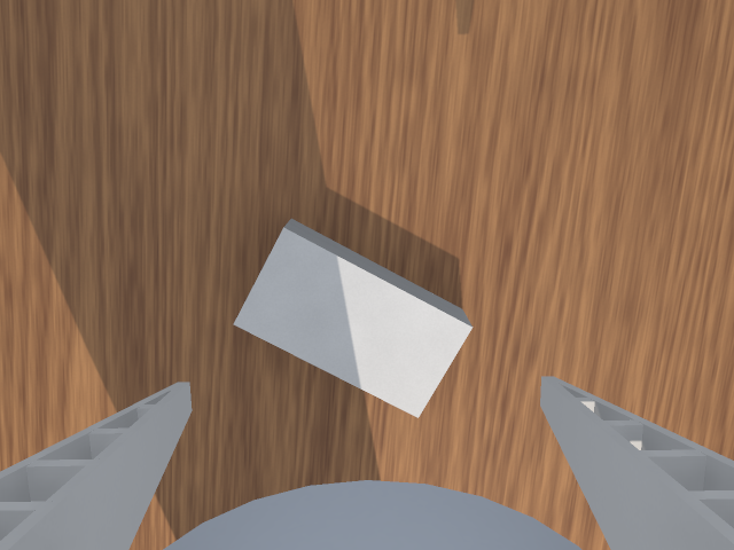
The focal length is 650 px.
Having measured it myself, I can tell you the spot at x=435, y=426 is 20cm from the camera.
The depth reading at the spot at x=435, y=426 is 20cm.
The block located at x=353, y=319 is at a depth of 17.3cm.
